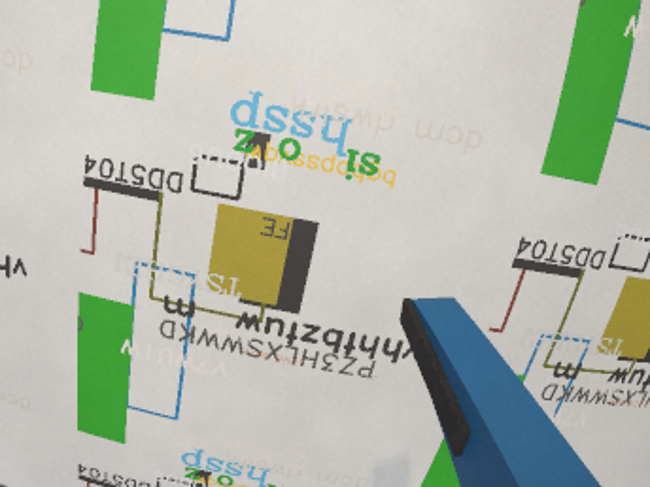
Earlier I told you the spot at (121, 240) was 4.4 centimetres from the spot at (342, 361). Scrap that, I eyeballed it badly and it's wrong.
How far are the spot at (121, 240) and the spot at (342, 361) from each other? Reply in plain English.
The straight-line distance between the spot at (121, 240) and the spot at (342, 361) is 5.3 centimetres.
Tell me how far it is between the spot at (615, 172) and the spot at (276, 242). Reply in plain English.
The distance from the spot at (615, 172) to the spot at (276, 242) is 6.9 centimetres.
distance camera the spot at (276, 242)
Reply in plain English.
The camera sees the spot at (276, 242) at a depth of 11.4 centimetres.
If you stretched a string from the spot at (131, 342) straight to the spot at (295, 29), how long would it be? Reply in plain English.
As the crow flies, the spot at (131, 342) to the spot at (295, 29) is 7.6 centimetres.
